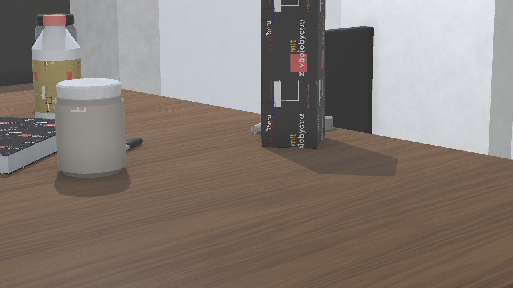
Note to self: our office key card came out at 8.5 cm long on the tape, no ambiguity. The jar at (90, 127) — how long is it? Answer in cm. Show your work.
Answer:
Depth ≈ 98.2 cm
Edge pixels: (88, 78), (92, 177)
Size in the image = √((92 − 88)² + (177 − 78)²) = 99 px
Focal length ≈ 940 px
Physical size = depth × size in the image / focal length = 98.2 × 99 / 940 = 10.3 cm
